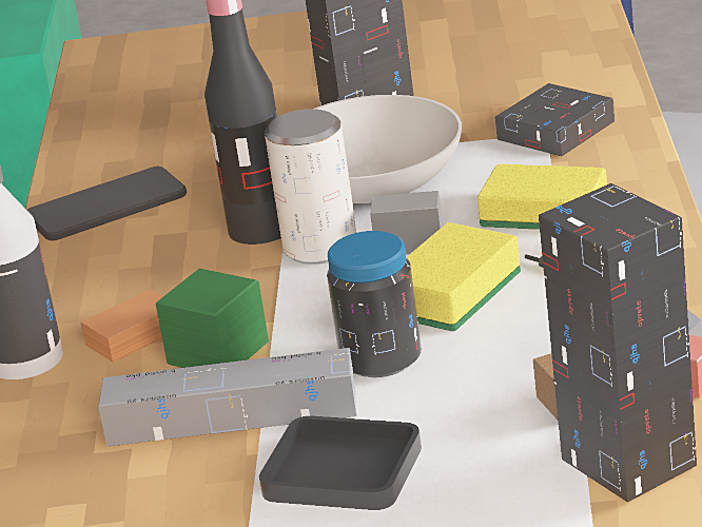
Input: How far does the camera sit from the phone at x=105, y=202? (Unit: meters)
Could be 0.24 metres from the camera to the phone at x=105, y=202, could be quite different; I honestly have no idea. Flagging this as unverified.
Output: 2.03
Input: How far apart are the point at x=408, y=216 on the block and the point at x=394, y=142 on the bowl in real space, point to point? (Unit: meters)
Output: 0.2
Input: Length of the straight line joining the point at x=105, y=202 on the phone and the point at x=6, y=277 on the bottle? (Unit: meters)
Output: 0.31
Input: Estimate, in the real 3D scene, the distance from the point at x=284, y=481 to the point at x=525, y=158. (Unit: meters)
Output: 0.54
